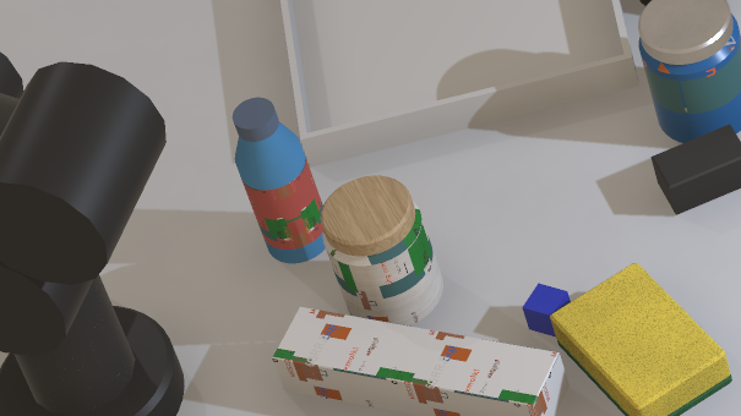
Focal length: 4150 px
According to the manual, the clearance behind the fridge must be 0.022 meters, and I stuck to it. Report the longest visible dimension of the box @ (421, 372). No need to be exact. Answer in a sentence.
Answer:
The longest visible dimension of the box @ (421, 372) is 0.2 meters.
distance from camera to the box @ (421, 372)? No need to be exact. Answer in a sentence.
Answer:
Seen from the camera, the box @ (421, 372) lies at a depth of 2.8 meters.
